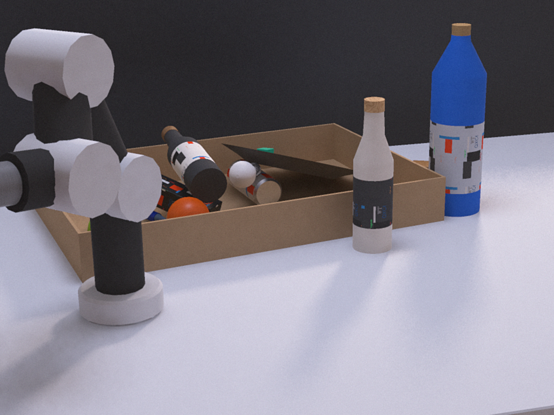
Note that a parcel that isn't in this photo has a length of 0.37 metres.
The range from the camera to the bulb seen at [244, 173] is 1.626 metres.
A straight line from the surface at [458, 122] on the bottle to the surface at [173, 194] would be 0.472 metres long.
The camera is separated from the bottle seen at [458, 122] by 1.597 metres.
